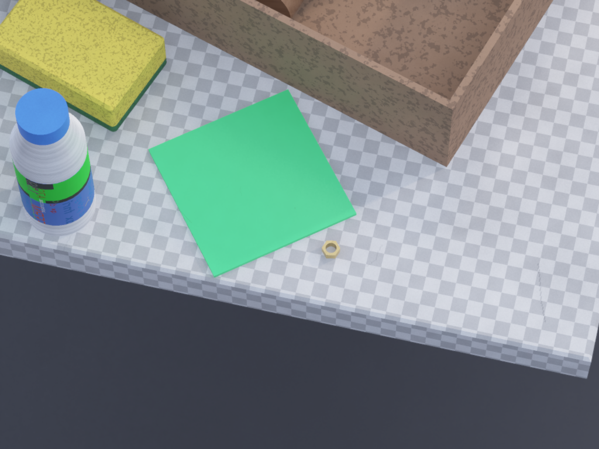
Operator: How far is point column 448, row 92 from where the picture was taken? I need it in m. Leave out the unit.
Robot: 1.61
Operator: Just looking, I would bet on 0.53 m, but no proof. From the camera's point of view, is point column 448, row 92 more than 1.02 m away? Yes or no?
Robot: Yes.
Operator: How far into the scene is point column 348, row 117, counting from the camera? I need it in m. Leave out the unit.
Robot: 1.61
